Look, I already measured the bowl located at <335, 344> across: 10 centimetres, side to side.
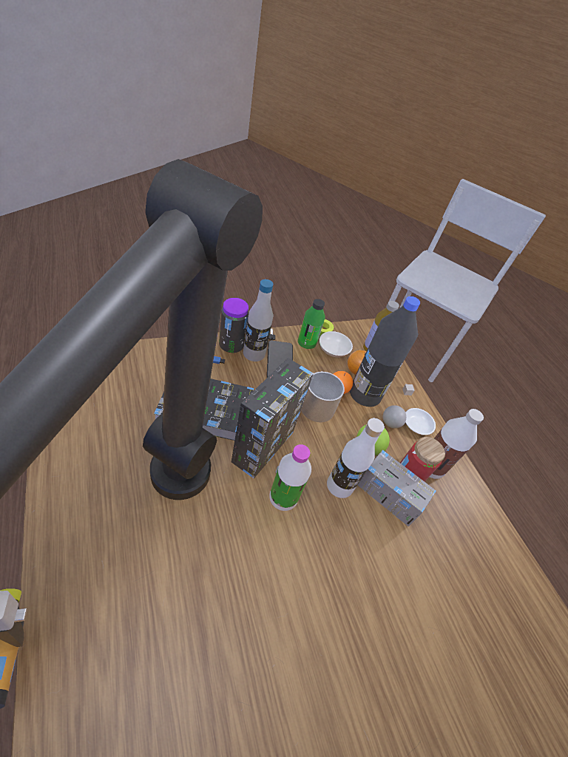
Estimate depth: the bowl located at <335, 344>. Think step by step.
Real span = 10.0 cm (given)
Edge pixels: (319, 344), (351, 344)
Apparent span = 351 - 319 = 32 px
Focal length ≈ 420 px
Distance from the camera = focal length × real span / apparent span = 420 × 10.0 / 32 = 131.2 cm
